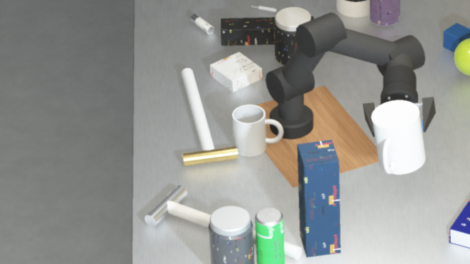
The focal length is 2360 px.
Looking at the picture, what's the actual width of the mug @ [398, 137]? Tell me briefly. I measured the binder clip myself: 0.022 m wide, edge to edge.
Close to 0.09 m.
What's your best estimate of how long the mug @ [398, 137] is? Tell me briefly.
About 0.14 m, I think.
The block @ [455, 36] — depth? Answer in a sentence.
The camera is 5.04 m from the block @ [455, 36].
